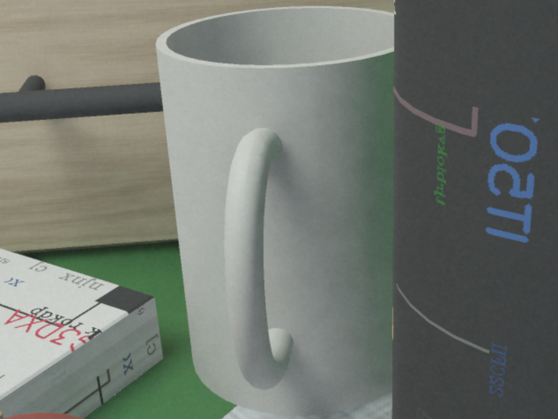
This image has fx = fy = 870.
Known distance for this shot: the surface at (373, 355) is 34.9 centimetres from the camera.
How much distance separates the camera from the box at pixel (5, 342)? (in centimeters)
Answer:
Approximately 35.1 centimetres
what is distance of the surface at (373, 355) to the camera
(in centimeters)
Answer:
34.9 centimetres
